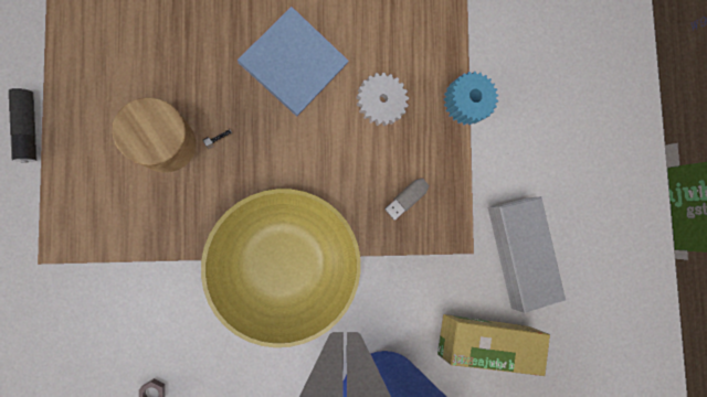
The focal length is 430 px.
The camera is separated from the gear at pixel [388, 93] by 35.5 centimetres.
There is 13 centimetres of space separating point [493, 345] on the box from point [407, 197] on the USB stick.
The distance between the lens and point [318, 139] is 33.9 centimetres.
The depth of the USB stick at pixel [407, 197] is 33.9 centimetres.
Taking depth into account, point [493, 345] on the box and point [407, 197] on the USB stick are 13 centimetres apart.
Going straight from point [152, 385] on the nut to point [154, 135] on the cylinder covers 17.3 centimetres.
